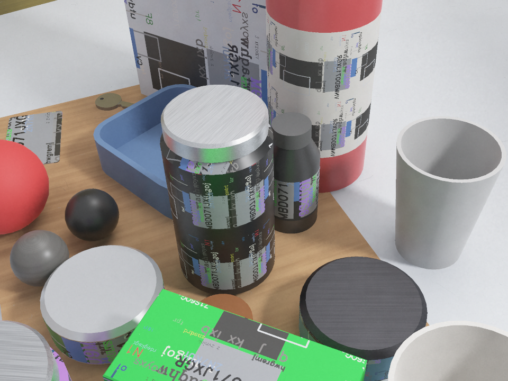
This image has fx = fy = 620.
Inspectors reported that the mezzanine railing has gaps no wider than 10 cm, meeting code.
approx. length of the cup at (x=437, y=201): 11.4 cm
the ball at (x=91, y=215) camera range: 48.2 cm
